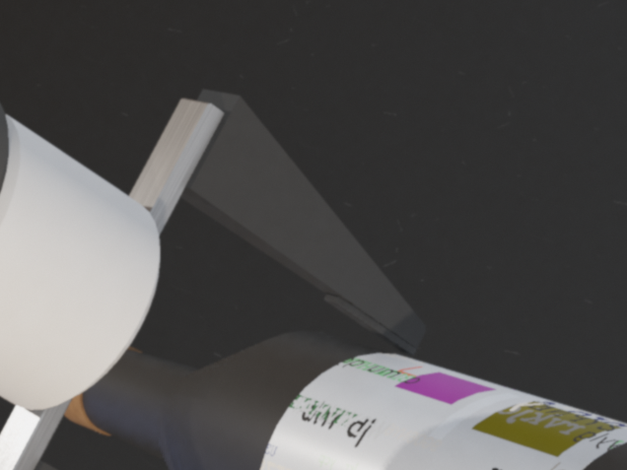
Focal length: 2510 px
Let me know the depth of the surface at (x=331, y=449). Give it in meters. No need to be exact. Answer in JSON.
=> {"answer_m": 0.67}
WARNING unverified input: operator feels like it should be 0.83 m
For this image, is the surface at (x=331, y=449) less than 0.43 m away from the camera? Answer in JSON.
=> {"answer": false}
